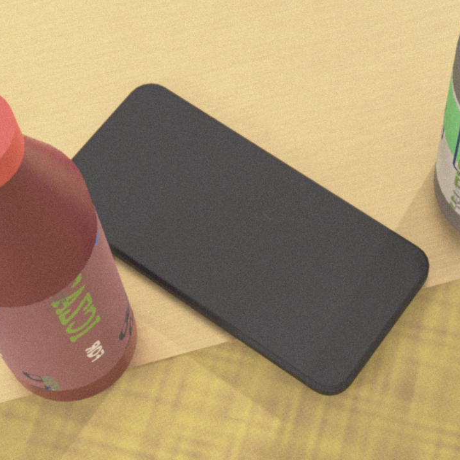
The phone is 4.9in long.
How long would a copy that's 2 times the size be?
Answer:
9.8in
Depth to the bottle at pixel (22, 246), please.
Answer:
Roughly 12.3in
